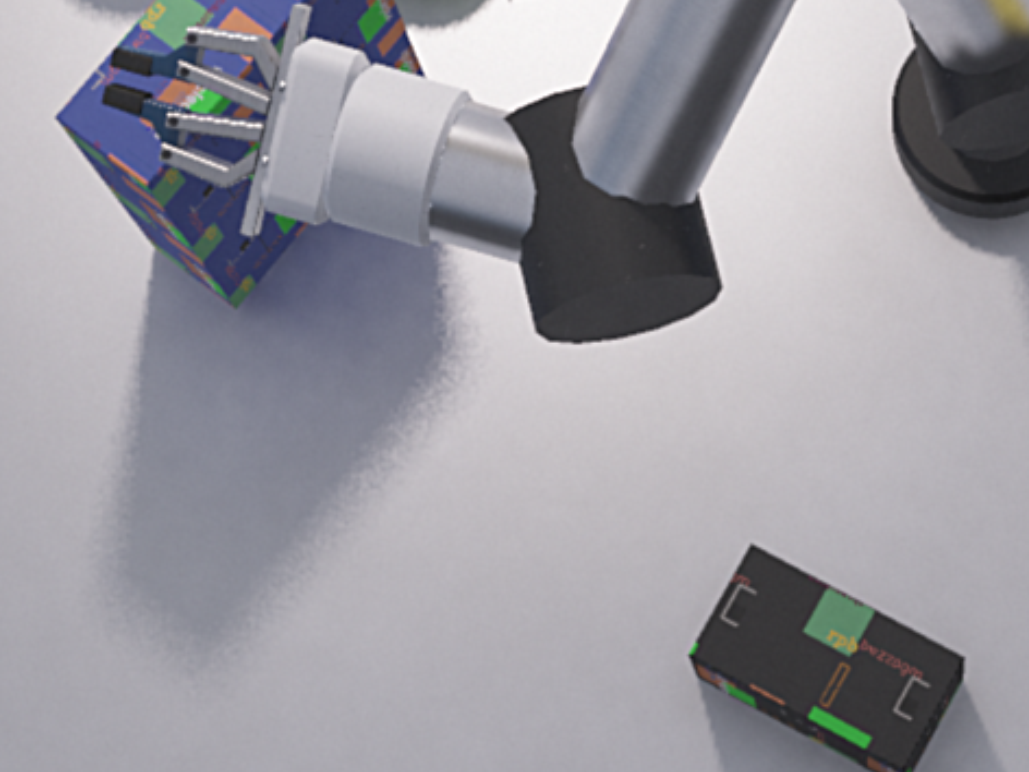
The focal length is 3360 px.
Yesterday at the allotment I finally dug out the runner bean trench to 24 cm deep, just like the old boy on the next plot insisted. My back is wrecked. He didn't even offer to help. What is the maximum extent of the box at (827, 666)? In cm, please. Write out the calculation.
Depth ≈ 171.0 cm
Opposite edges: (716, 605), (939, 725)
Apparent size = sqrt((939 - 716)^2 + (725 - 605)^2) = 253 px
True size = depth * apparent size / focal length = 171.0 * 253 / 3360 = 12.9 cm
